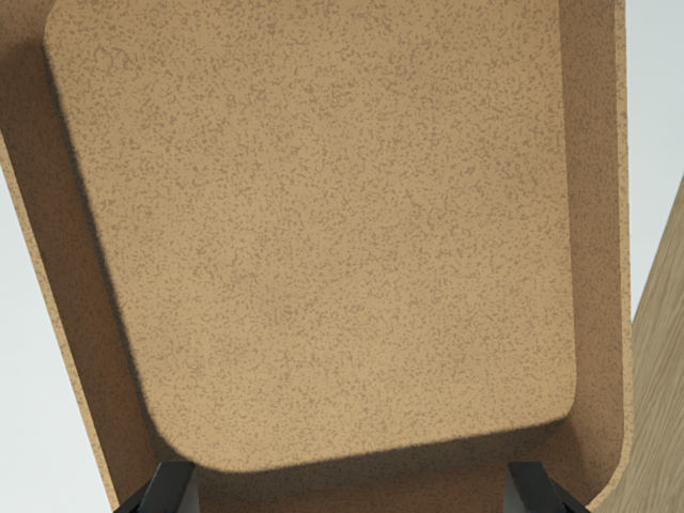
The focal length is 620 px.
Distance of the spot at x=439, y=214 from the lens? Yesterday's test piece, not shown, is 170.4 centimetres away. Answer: roughly 32.4 centimetres
